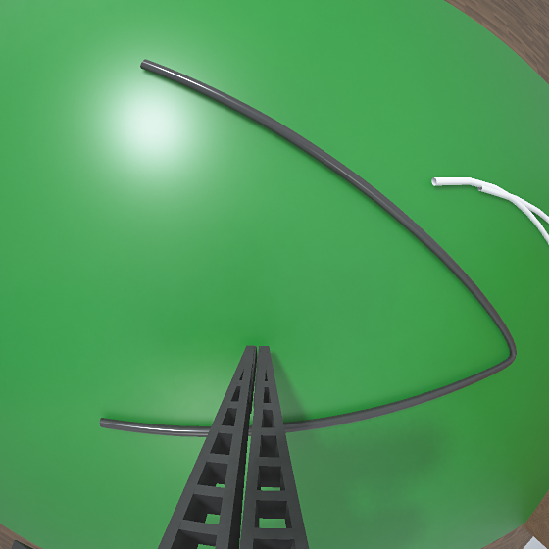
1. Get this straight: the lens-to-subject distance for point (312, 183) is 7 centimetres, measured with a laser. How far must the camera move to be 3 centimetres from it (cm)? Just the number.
4
